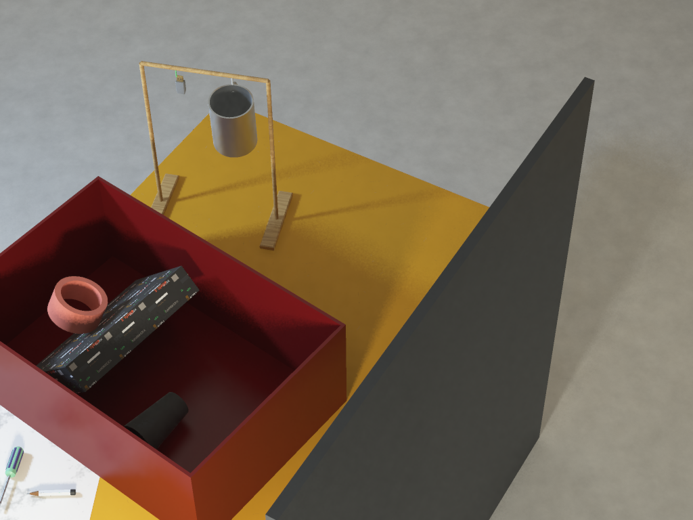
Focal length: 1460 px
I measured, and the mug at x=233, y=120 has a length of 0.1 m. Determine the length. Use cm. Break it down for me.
Actual size = 10.0 cm (your figure)
Answer: 10.0 cm
